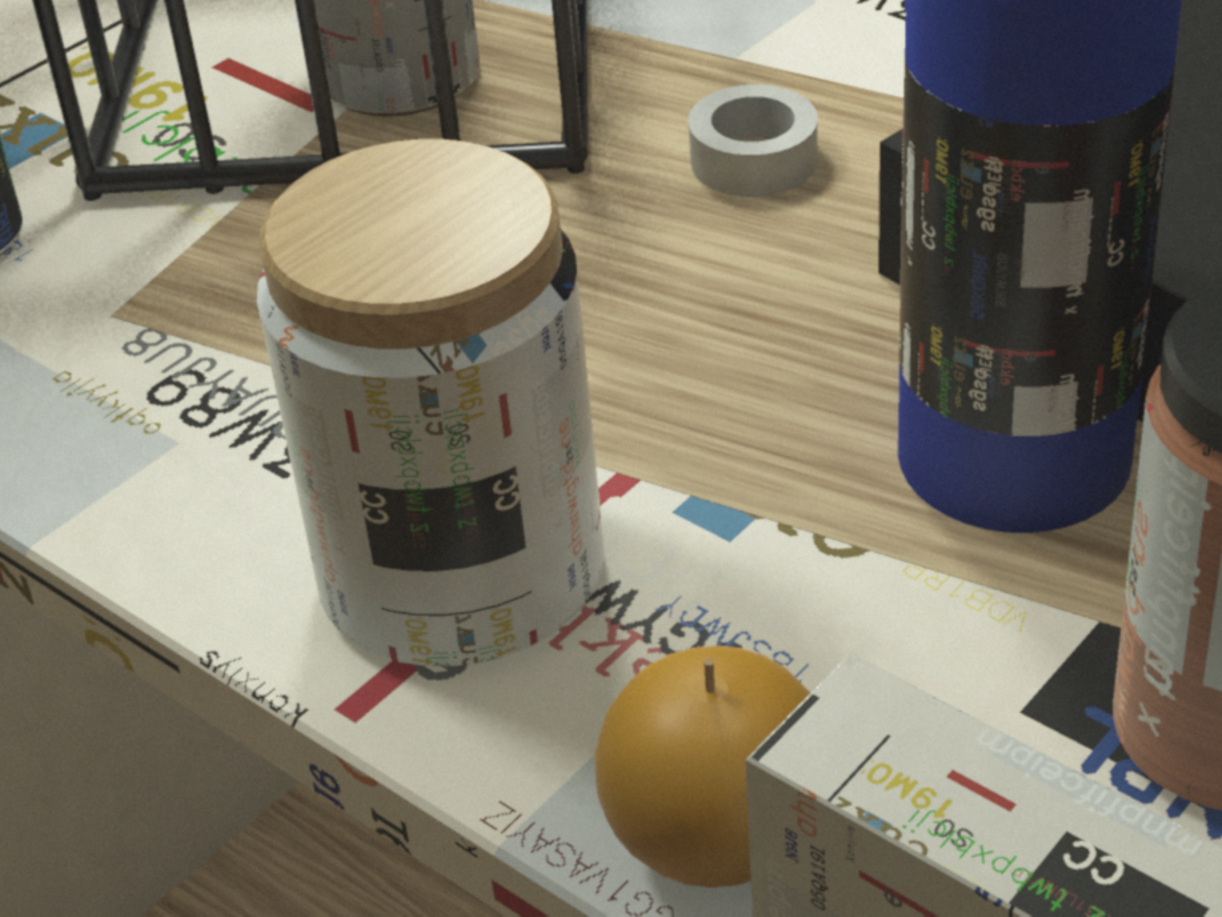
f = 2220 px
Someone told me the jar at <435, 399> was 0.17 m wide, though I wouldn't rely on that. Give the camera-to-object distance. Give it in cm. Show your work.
Real span: about 8.4 cm
Edge pixels: (282, 418), (588, 387)
Span in the image = sqrt((588 - 282)^2 + (418 - 387)^2) = 308 px
Depth = focal length * real span / span in the image = 2220 * 8.4 / 308 = 60.5 cm
